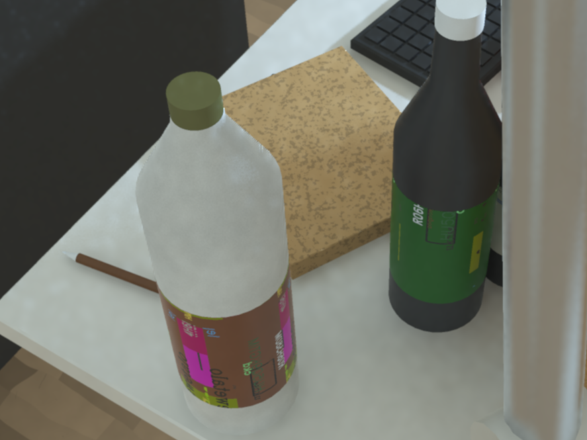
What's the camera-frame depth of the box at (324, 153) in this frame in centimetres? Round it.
About 97 cm.

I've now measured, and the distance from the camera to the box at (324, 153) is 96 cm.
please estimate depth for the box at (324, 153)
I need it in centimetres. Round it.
96 cm.

